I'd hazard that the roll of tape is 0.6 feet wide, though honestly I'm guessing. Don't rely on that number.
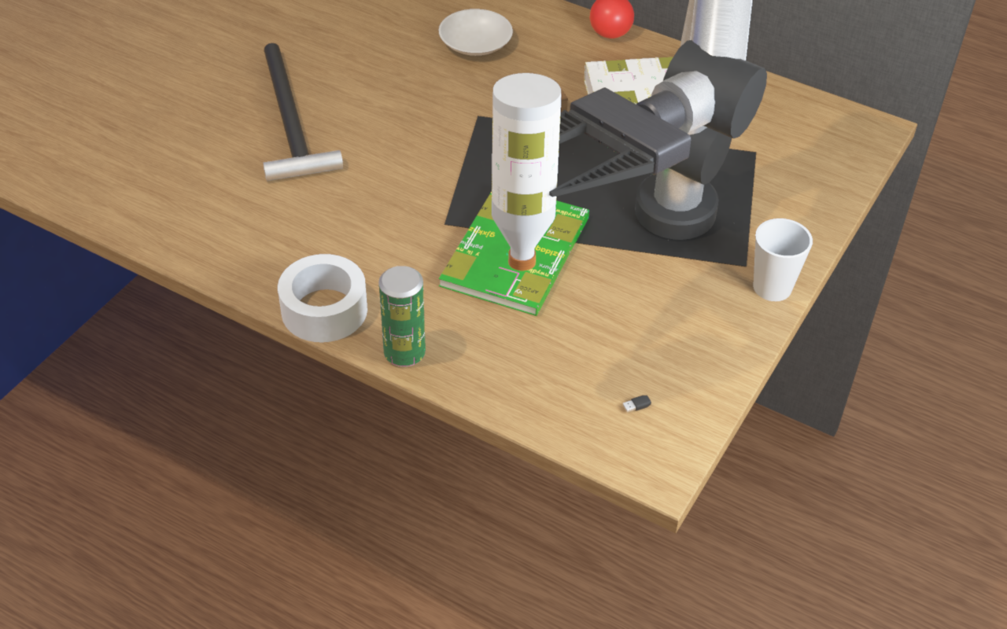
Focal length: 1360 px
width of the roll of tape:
0.4 feet
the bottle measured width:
0.2 feet
